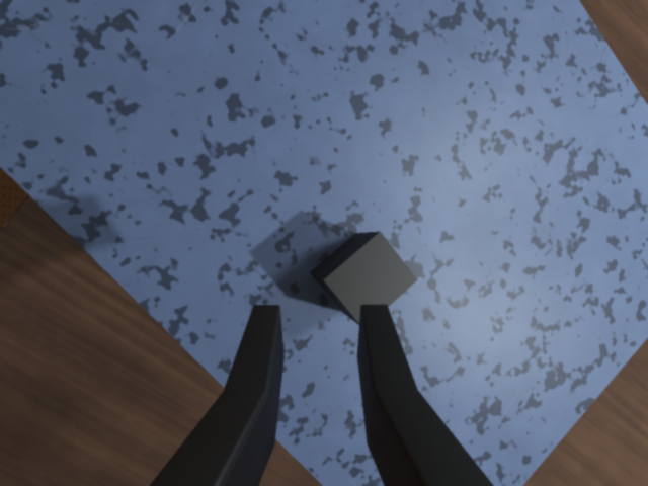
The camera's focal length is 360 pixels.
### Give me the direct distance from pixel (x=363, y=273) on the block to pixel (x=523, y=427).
~17 centimetres

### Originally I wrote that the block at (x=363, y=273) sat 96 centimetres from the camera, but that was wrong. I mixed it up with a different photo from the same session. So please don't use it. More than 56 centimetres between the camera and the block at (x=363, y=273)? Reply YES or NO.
NO

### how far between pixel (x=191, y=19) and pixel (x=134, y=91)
It's about 5 centimetres.

